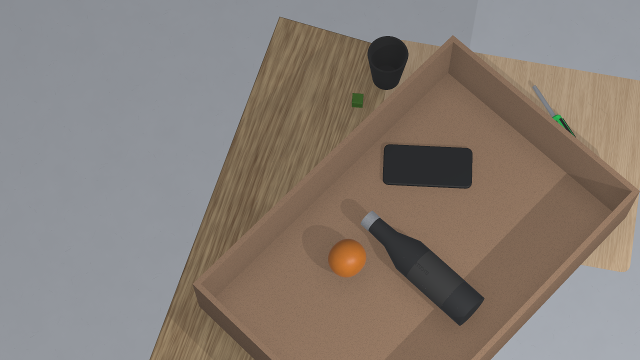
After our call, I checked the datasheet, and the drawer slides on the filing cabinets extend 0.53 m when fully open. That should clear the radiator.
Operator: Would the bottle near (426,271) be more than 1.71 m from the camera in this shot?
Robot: yes
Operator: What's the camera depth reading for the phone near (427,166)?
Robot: 2.43 m
